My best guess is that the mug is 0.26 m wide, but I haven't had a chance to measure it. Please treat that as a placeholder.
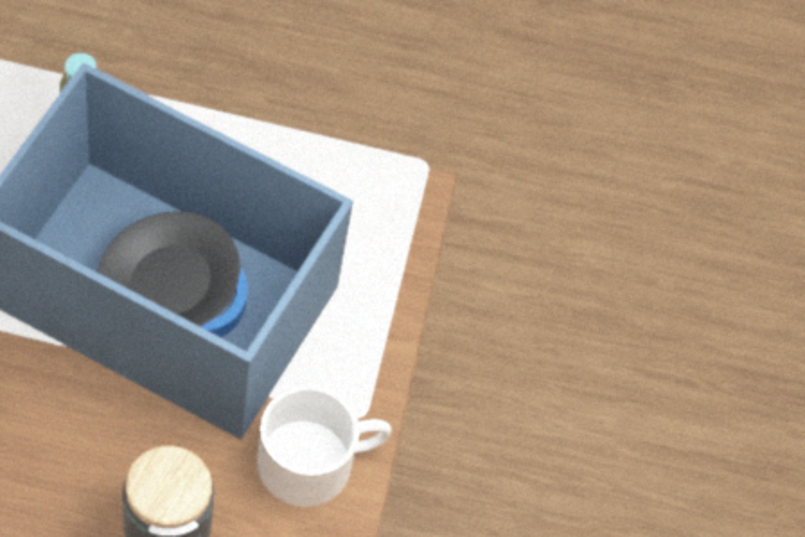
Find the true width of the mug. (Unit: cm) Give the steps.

Depth ≈ 198.8 cm
Edges: (268, 489), (346, 402)
Size in pixels = √((346 − 268)² + (489 − 402)²) = 117 px
Focal length ≈ 2080 px
Real size = depth × size in pixels ÷ focal length = 198.8 × 117 ÷ 2080 = 11.2 cm
